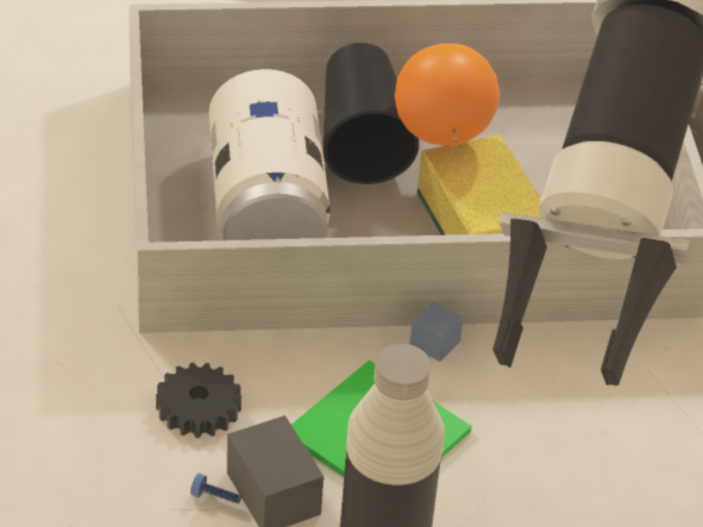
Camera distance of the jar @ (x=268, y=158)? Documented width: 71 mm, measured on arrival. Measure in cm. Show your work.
Actual span ≈ 7.1 cm (your figure)
Endpoints: (213, 159), (321, 151)
Apparent span = √((321 - 213)² + (159 - 151)²) = 108 px
Focal length ≈ 2150 px
Distance from the camera = focal length × actual span / apparent span = 2150 × 7.1 / 108 = 141.3 cm
